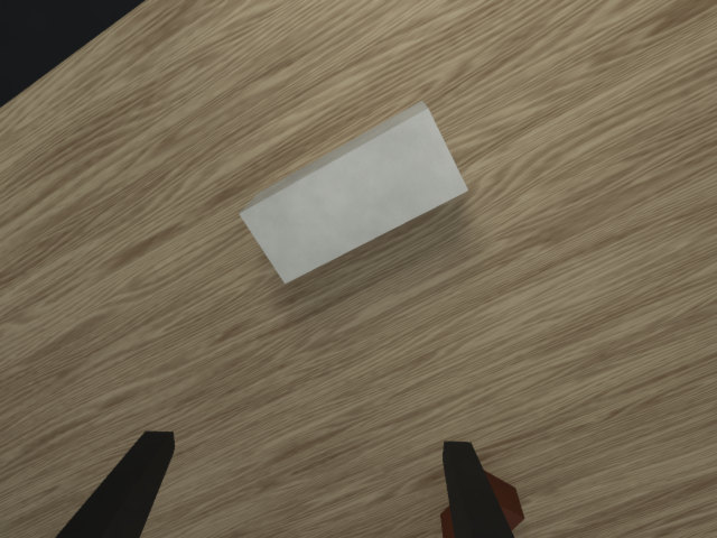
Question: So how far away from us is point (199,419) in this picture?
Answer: Estimated at 524 millimetres.

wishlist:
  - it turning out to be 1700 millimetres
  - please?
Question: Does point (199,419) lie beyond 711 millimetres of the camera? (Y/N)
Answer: N

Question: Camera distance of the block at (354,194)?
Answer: The camera is 365 millimetres from the block at (354,194).

